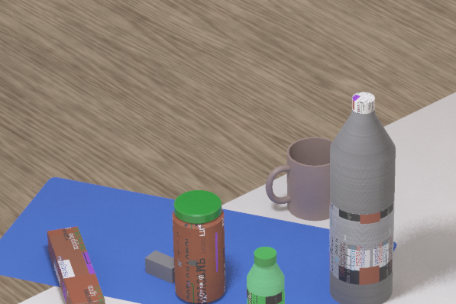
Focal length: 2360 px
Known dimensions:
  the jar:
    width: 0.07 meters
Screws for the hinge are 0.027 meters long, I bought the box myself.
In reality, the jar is 0.07 meters wide.
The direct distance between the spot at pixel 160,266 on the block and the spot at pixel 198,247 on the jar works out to 0.12 meters.
